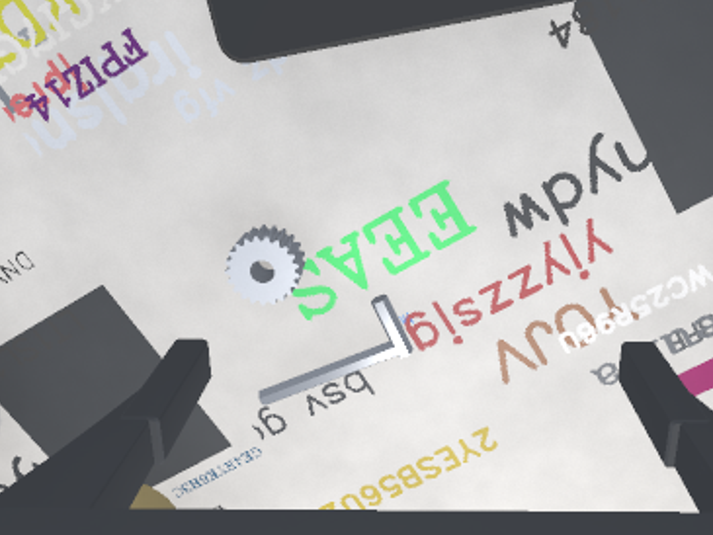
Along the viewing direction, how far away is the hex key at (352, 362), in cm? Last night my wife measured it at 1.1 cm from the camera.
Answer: I think there's been a mix-up: it looks like 30.6 cm, not 1.1 cm.
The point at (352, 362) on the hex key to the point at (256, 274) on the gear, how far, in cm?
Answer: About 5.9 cm.
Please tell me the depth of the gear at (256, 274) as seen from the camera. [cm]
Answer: Around 29.1 cm.
